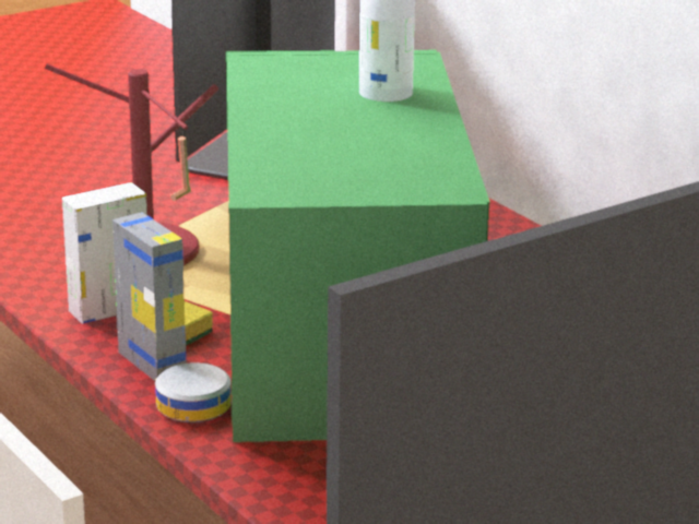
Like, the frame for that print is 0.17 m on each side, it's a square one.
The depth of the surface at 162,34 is 3.4 m.
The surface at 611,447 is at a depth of 1.9 m.
